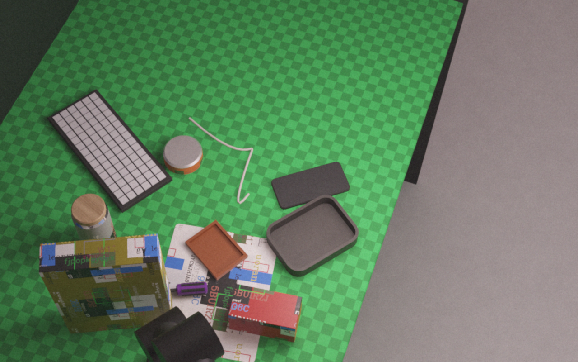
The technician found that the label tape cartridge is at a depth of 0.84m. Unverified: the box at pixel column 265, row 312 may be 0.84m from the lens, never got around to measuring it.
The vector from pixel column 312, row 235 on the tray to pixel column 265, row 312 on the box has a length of 0.23m.
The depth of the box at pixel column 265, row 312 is 1.71m.
